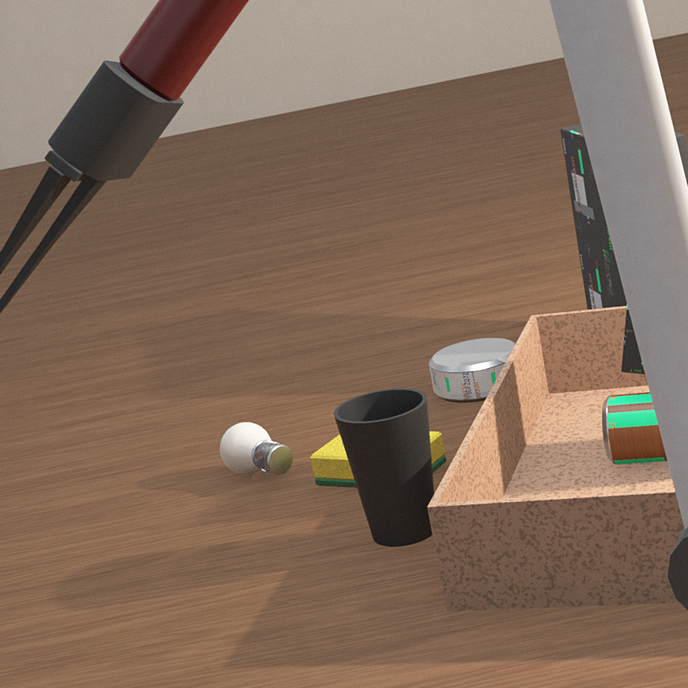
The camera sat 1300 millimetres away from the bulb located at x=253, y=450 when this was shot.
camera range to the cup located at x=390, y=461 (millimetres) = 1105
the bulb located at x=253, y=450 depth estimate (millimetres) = 1300
